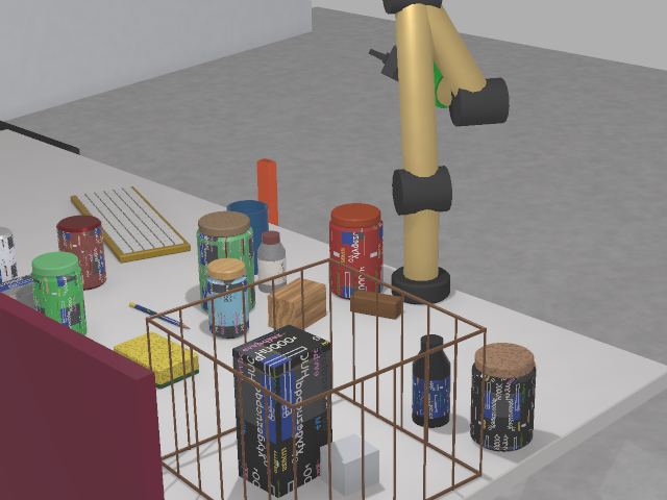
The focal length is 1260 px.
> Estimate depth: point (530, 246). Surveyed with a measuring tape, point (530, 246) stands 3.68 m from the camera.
3.68 m
